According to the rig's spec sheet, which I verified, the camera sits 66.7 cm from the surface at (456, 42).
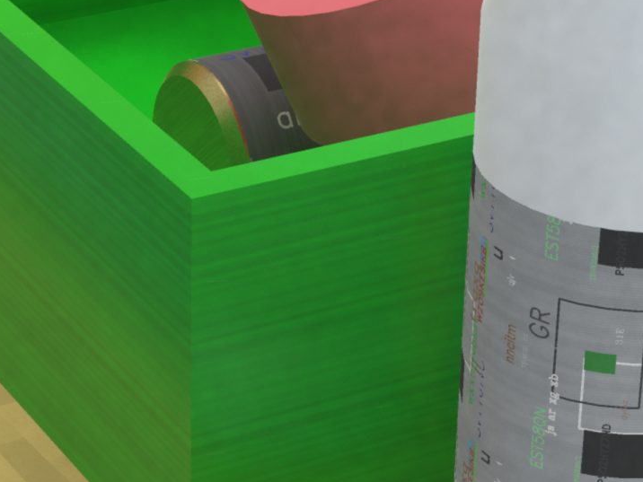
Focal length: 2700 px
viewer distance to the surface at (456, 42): 66.7 cm
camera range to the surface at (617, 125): 50.5 cm
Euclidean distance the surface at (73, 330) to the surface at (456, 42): 11.8 cm
